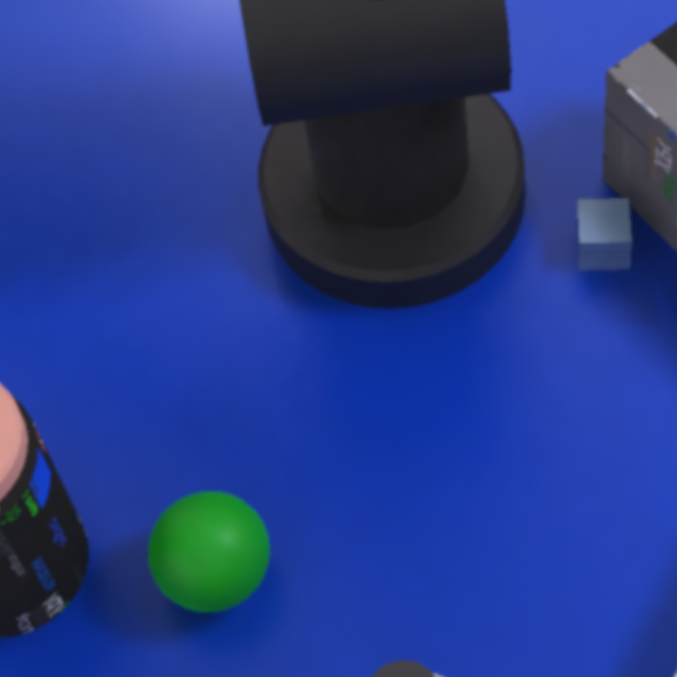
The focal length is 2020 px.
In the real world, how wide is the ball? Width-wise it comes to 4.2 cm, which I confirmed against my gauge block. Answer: 4.2 cm
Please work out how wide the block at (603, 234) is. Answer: 2 cm
